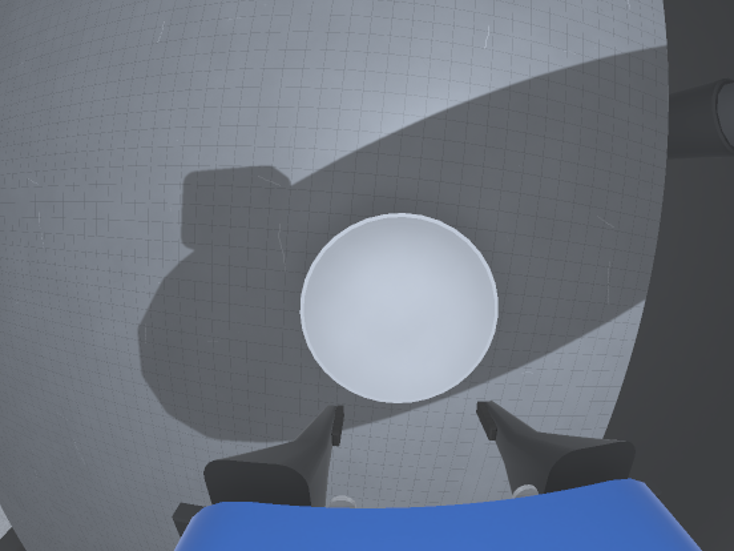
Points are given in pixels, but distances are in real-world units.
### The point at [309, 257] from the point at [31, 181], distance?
36.4cm

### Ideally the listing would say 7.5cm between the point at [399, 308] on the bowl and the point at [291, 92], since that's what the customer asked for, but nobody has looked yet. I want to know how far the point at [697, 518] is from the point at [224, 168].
295.9cm

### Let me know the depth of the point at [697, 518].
147.4cm

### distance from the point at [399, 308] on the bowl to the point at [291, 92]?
21.2cm

